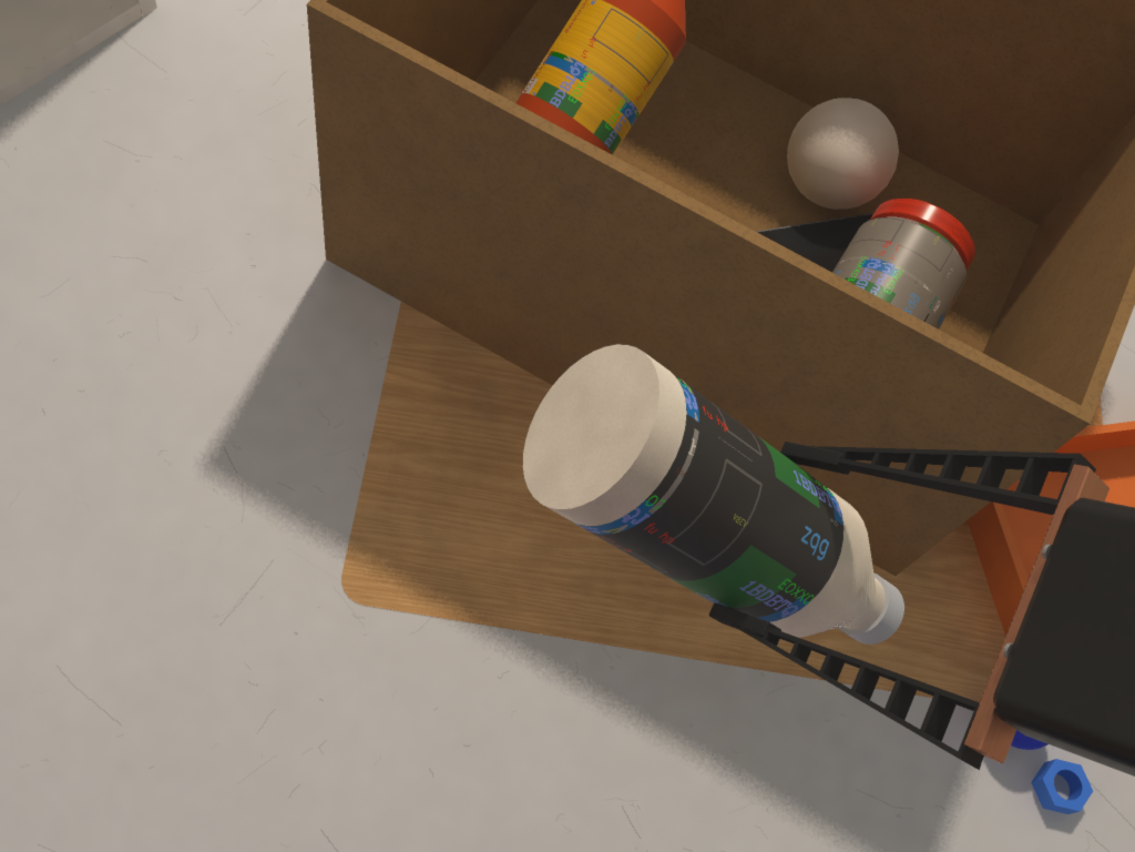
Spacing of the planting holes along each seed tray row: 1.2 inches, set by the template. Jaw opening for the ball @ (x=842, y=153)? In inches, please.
2.8 inches
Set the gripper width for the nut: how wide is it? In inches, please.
1.2 inches
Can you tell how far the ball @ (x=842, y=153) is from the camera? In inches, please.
30.2 inches
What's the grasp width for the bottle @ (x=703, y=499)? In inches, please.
2.5 inches
